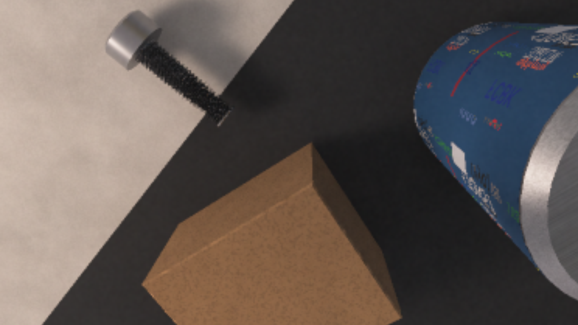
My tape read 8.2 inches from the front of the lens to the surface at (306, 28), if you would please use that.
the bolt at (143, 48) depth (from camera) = 7.8 inches
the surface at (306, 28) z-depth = 8.2 inches
